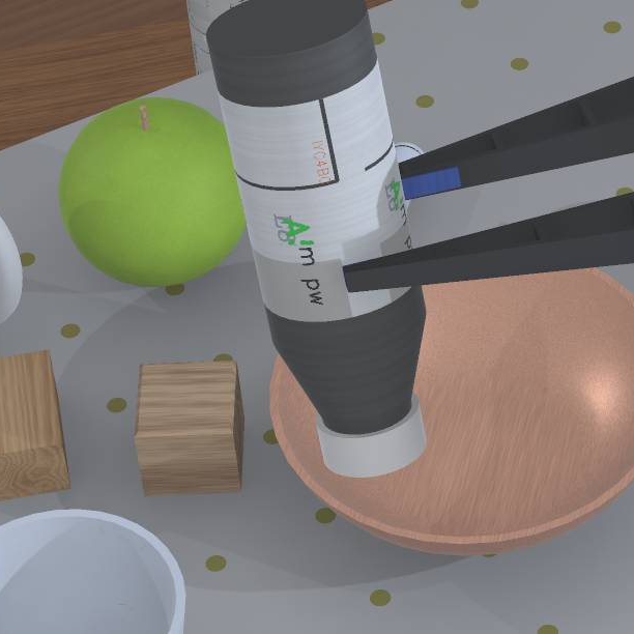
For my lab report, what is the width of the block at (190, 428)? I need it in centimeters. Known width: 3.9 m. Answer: About 3.9 cm, going by the photo. Is 3.9 m a typo?
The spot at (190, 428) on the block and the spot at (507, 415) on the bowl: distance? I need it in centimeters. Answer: approximately 11.6 cm
